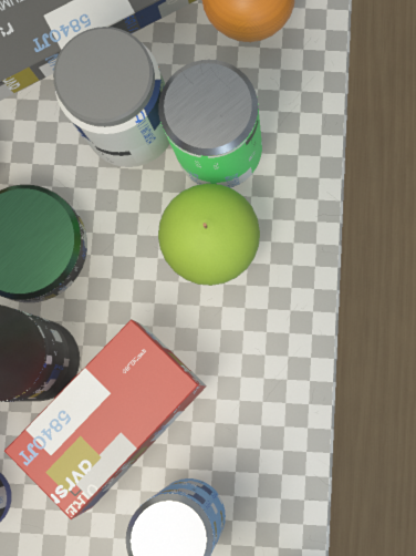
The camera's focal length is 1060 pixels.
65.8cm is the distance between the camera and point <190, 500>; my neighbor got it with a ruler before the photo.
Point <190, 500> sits 65.8cm from the camera.
